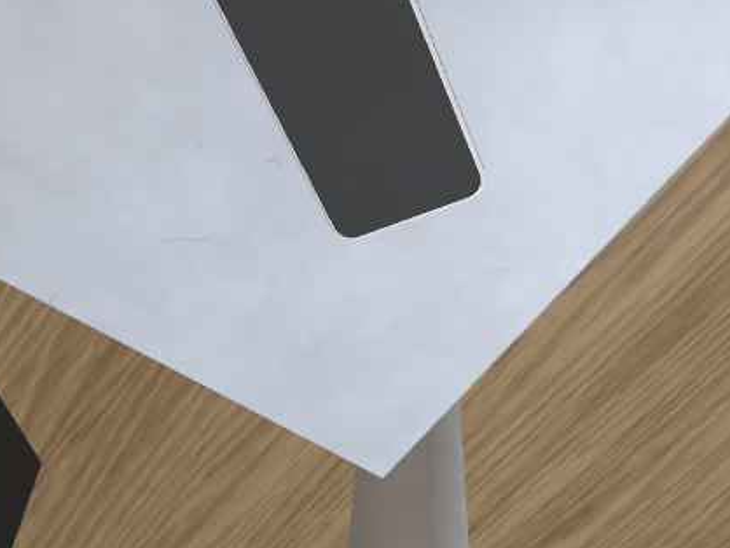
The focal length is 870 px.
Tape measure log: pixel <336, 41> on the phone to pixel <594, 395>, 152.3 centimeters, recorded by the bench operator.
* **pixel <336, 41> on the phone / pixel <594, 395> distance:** 152.3 centimeters
